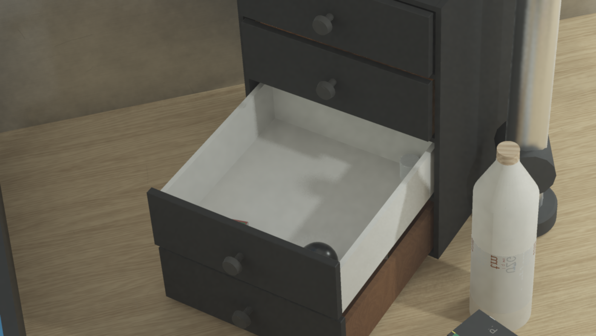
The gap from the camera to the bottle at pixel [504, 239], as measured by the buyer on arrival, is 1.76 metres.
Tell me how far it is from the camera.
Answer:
1.76 metres
